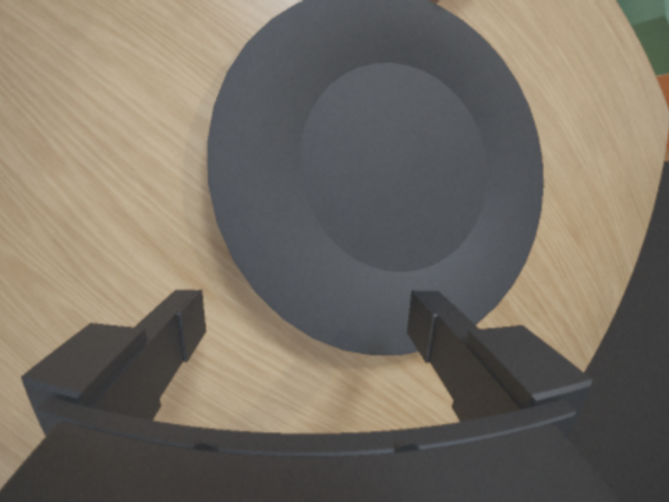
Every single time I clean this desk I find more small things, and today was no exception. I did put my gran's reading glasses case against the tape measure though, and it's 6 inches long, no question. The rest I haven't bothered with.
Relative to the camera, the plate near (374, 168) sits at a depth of 6.7 inches.
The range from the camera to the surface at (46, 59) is 4.4 inches.
